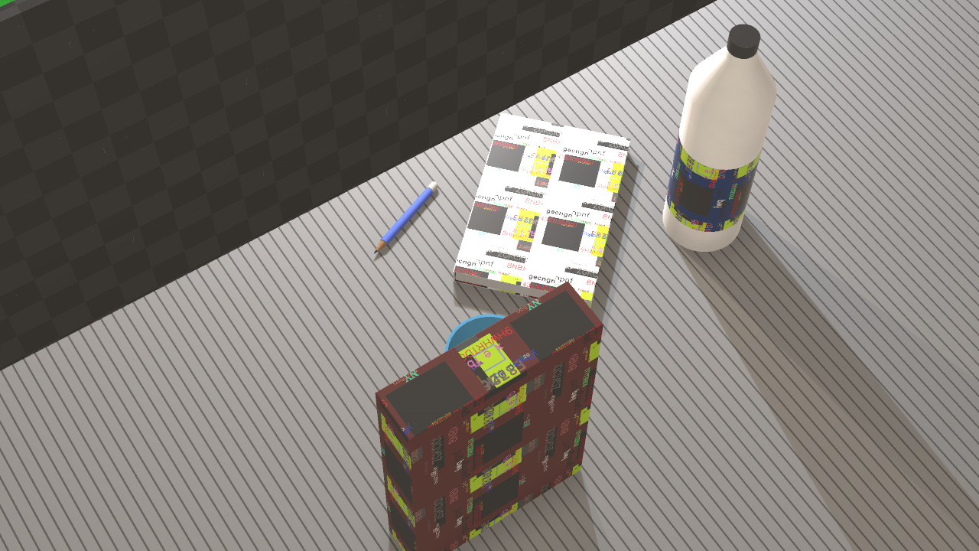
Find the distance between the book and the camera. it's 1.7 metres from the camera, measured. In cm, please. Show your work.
Depth = 170.0 cm (given)
So the depth is 170.0 cm.
